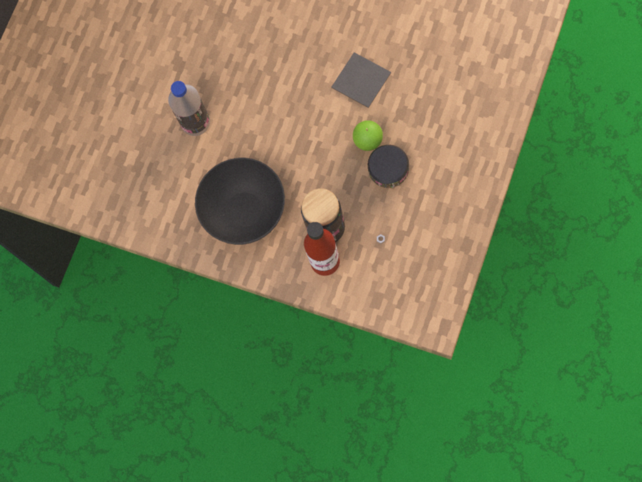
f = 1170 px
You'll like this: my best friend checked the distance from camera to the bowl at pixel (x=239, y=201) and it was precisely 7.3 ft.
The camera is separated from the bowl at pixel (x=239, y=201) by 7.3 ft.
